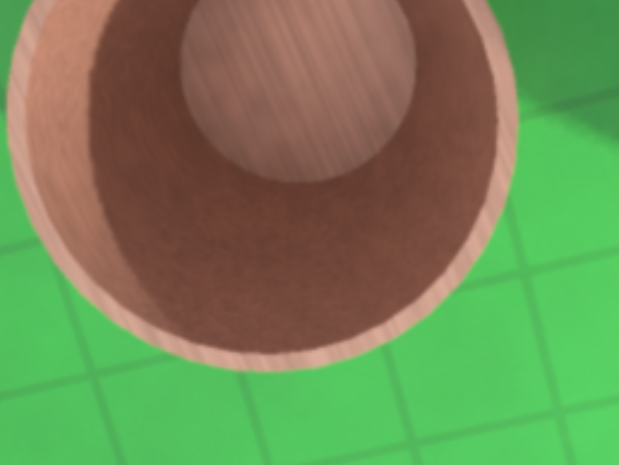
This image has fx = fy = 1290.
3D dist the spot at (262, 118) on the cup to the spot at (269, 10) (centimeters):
2.3
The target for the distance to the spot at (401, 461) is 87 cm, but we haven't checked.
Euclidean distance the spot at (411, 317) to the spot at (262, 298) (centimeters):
3.4
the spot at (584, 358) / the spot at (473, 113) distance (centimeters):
9.6
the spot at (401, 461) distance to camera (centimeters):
30.3
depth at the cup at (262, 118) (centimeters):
28.1
